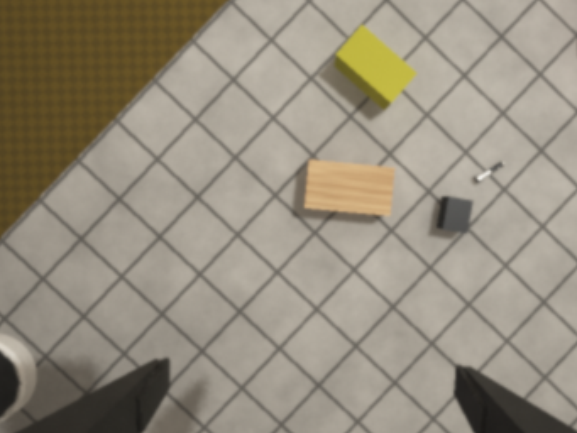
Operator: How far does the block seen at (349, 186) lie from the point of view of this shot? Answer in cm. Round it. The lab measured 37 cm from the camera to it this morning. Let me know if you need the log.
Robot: 37 cm
